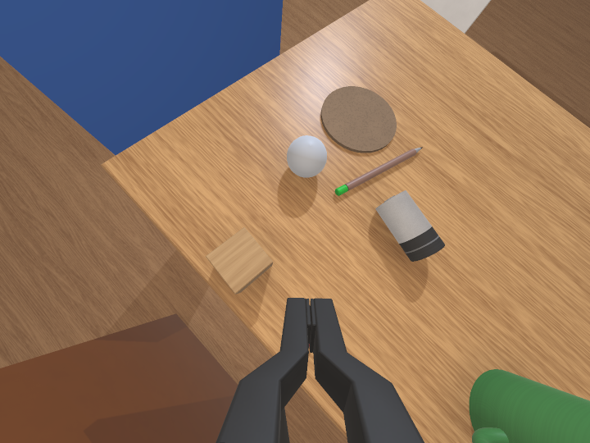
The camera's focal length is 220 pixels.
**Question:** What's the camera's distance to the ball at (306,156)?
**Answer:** I'd say 0.195 m.

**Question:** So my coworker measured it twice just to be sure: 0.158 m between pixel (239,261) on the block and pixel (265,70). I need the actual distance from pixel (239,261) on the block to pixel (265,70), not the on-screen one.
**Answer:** The answer is 0.158 m.

